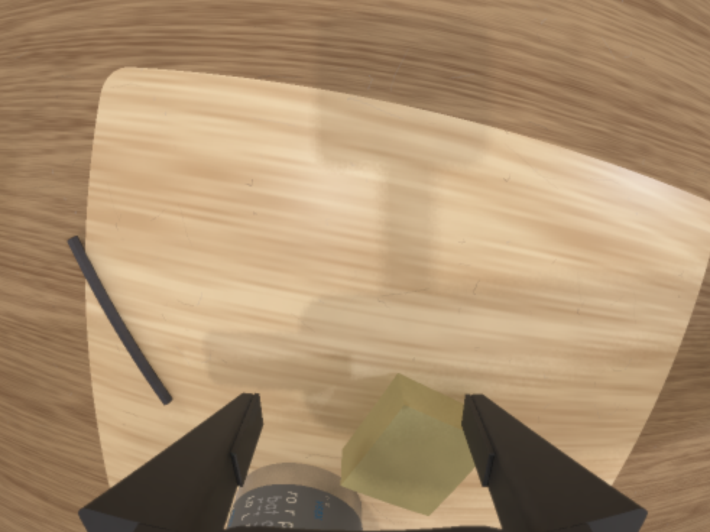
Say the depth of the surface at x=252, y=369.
That's 17 cm.
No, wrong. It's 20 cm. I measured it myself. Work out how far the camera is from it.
It's 20 cm, as stated.
